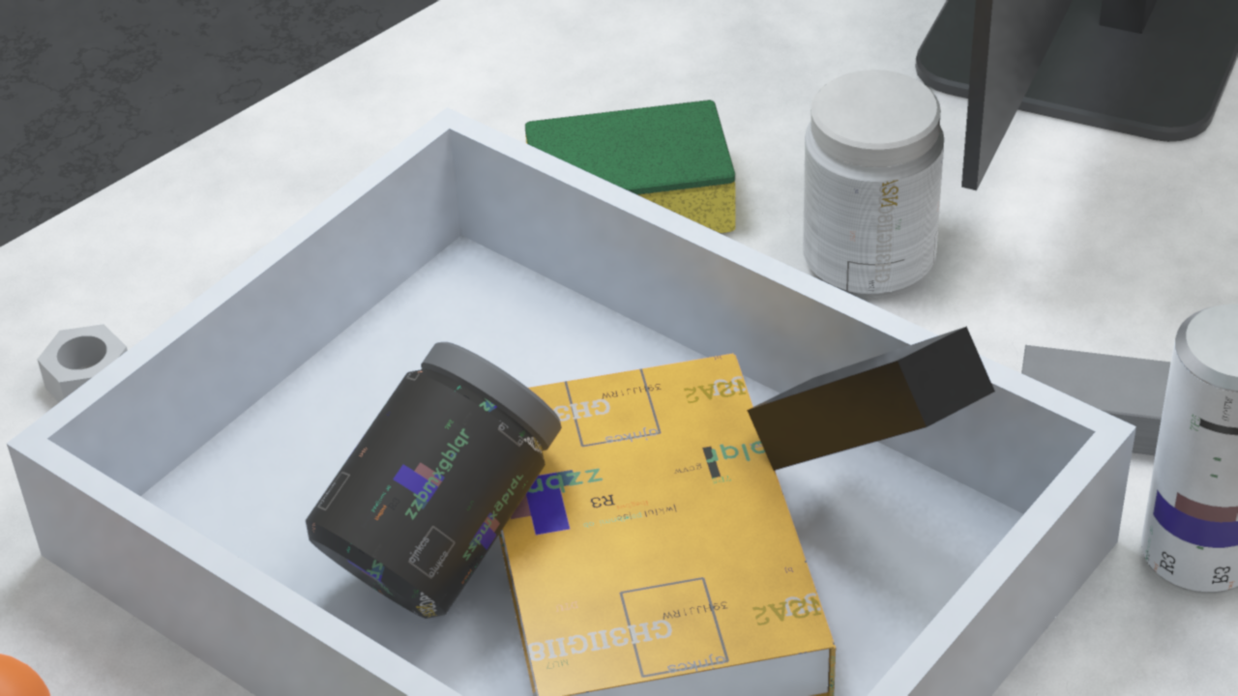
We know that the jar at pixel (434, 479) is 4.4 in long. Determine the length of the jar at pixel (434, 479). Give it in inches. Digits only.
4.4
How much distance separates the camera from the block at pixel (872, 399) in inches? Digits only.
40
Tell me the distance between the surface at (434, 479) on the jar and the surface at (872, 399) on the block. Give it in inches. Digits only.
7.7
